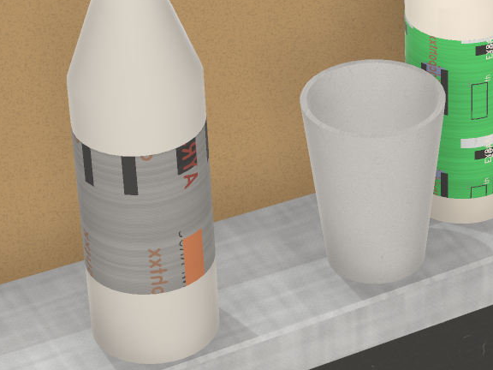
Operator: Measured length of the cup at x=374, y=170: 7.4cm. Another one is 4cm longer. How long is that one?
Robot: 11.4cm.
